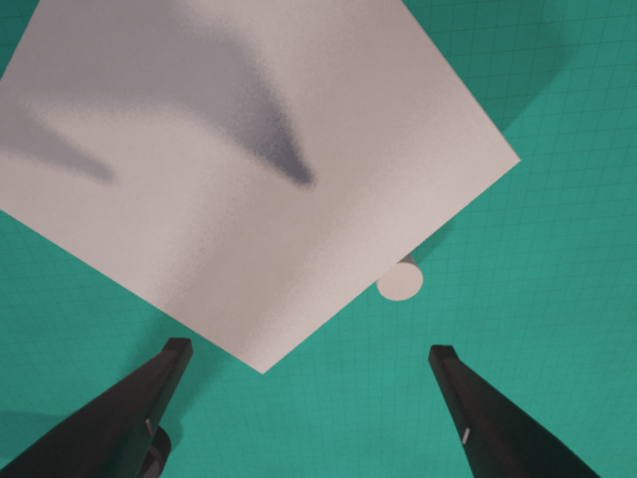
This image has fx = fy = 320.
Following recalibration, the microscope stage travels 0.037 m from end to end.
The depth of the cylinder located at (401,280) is 0.205 m.
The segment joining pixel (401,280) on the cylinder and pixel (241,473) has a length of 0.282 m.
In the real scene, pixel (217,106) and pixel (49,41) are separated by 0.072 m, point to point.
